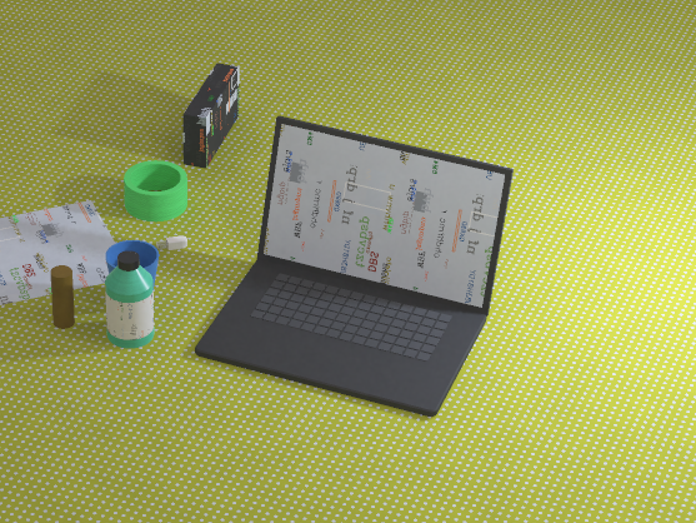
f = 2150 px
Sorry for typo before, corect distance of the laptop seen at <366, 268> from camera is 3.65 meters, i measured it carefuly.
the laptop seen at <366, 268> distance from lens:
3.65 meters.
